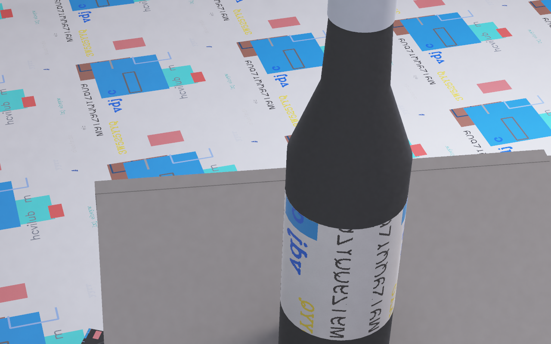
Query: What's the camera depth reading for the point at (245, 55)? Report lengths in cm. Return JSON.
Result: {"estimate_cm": 192.6}
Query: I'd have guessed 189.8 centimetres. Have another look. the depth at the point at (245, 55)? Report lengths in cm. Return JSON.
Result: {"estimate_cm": 192.6}
